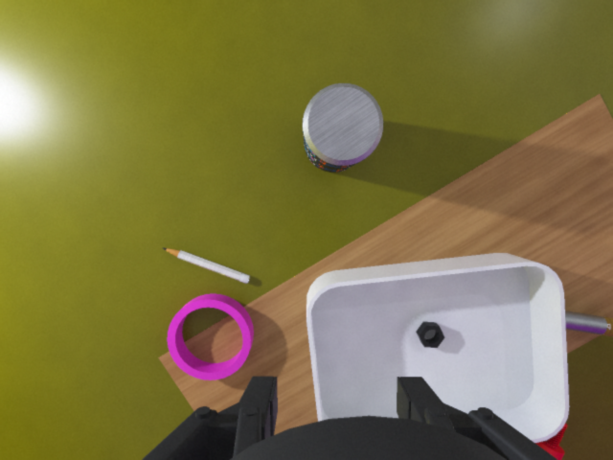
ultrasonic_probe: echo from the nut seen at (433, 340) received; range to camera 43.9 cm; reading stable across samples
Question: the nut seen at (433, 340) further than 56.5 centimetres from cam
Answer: nope

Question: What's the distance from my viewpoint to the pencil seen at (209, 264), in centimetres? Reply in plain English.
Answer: The range from the camera to the pencil seen at (209, 264) is 43.3 centimetres.

